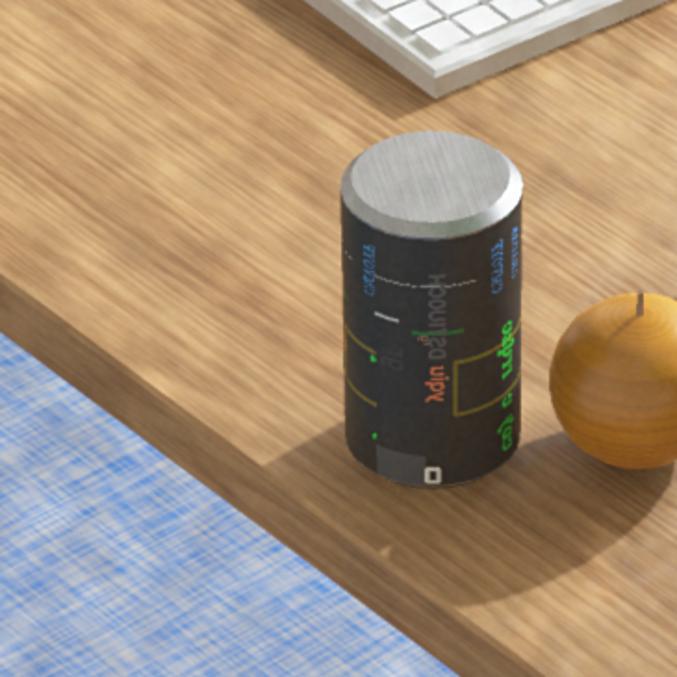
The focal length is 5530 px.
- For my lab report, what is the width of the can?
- For the can, the width is 0.06 metres.
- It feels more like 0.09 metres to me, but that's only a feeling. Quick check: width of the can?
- The width across the can works out to 0.06 metres.
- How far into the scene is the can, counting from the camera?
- The can is at a depth of 2 metres.
